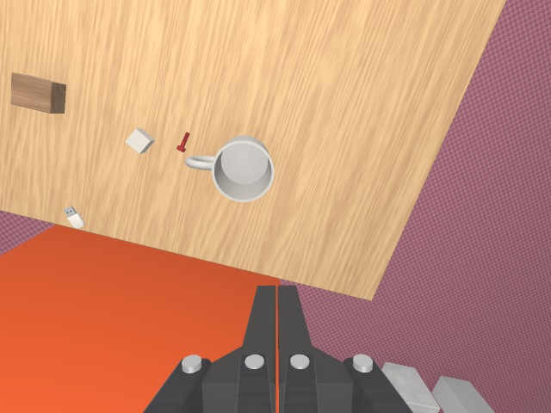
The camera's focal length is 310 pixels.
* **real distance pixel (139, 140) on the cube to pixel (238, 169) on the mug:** 13.2 centimetres.
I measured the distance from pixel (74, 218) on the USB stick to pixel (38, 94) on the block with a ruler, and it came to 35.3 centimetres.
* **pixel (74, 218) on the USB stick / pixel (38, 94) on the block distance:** 35.3 centimetres.
